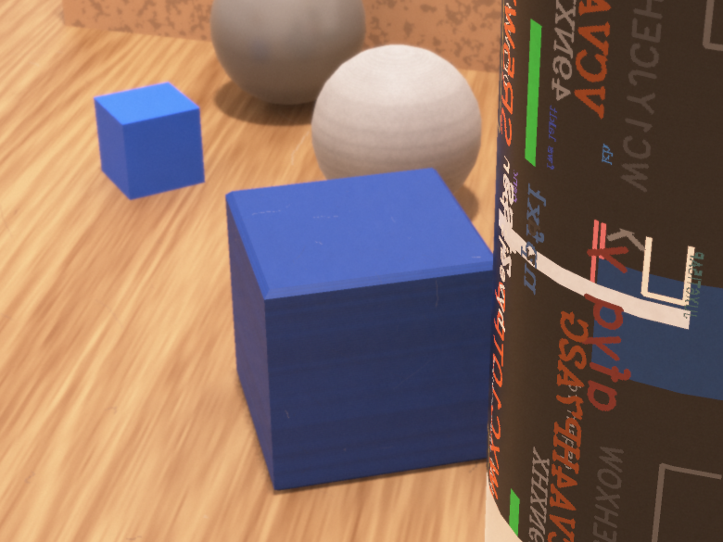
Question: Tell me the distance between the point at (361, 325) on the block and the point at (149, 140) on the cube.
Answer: Roughly 13 cm.

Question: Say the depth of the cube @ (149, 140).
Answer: Roughly 36.2 cm.

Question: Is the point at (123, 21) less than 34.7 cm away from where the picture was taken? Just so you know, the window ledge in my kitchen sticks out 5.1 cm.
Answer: No.

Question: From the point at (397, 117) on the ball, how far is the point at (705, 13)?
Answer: Roughly 19.2 cm.

